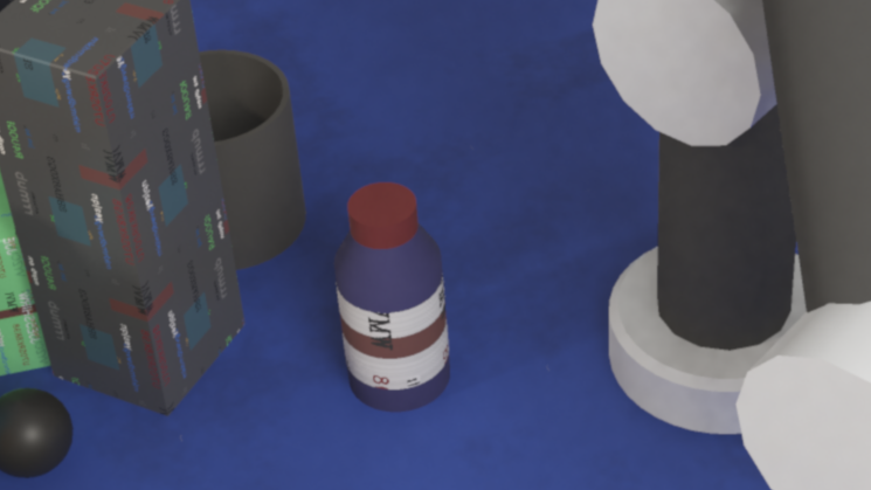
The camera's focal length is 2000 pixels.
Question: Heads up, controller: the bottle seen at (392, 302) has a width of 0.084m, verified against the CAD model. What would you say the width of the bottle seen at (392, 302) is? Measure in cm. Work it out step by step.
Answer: True size: about 8.4 cm (as stated)
No estimate is needed, so the answer is 8.4 cm.
